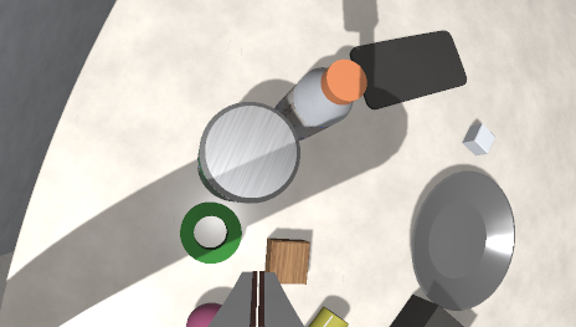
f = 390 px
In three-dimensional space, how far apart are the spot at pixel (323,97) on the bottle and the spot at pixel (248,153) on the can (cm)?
Roughly 6.7 cm in a straight line.
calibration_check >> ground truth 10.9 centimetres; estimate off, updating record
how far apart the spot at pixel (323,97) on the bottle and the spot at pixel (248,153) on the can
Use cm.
From what you told me, 10.9 cm.
